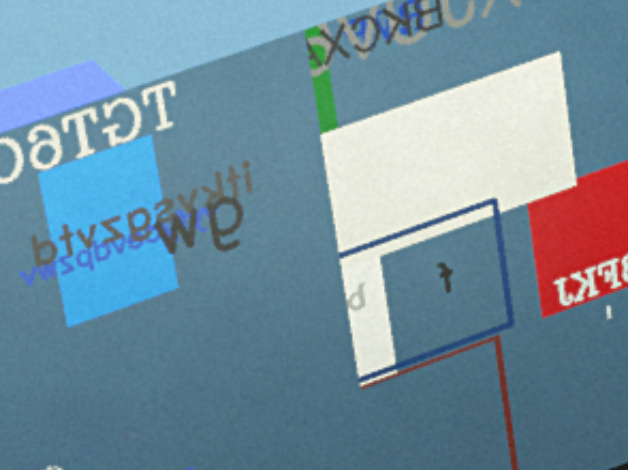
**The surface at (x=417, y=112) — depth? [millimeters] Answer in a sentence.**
I'd estimate 671 millimetres.

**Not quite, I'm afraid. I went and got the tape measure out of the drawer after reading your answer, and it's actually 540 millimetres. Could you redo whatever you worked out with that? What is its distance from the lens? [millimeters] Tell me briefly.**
According to the information above, 540 millimetres.

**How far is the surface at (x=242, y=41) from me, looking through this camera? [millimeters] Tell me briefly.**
Depth: 527 millimetres.

